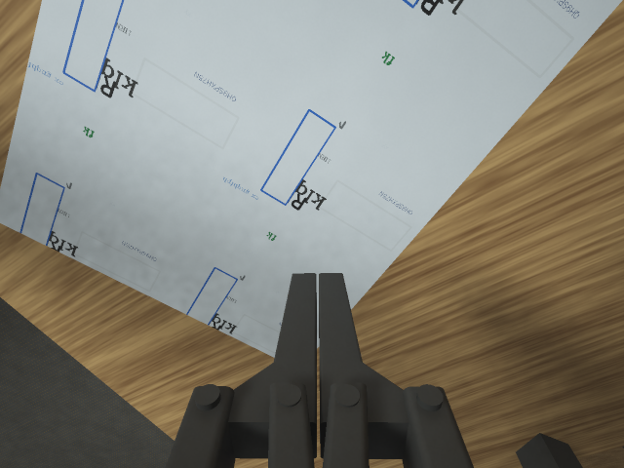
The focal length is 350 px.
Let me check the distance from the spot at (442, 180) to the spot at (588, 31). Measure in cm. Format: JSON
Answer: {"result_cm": 8.4}
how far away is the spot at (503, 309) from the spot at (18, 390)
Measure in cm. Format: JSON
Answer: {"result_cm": 191.3}
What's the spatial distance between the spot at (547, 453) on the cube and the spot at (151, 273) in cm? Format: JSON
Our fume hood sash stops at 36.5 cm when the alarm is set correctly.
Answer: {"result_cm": 30.3}
